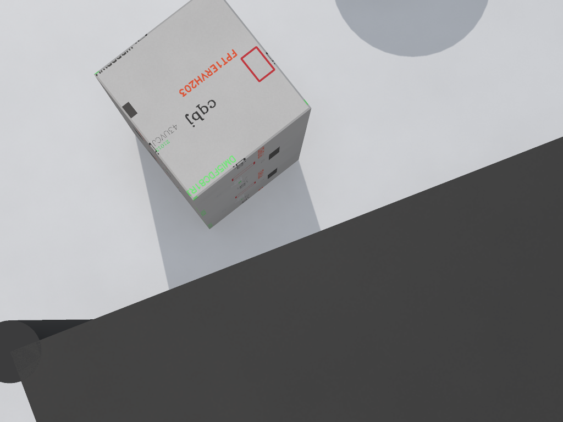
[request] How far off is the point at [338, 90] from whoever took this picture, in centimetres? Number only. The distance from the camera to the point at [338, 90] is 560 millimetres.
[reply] 56
